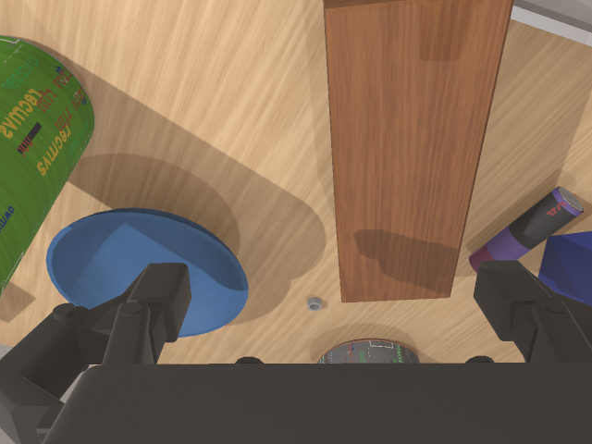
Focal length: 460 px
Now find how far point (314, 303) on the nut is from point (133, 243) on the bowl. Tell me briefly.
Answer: Roughly 5 inches.
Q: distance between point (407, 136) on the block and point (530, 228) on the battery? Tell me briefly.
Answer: Roughly 5.2 inches.
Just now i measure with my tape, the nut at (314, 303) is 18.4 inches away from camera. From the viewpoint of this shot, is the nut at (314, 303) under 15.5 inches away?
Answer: No
